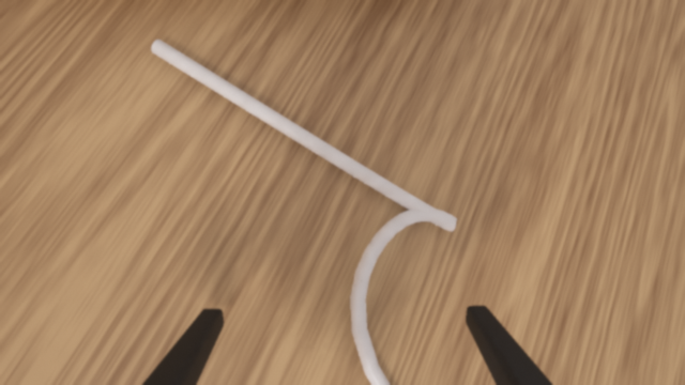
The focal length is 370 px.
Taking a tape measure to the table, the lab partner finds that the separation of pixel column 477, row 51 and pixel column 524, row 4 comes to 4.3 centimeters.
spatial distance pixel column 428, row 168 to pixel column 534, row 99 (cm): 6.8
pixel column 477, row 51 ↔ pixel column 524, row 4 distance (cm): 4.3
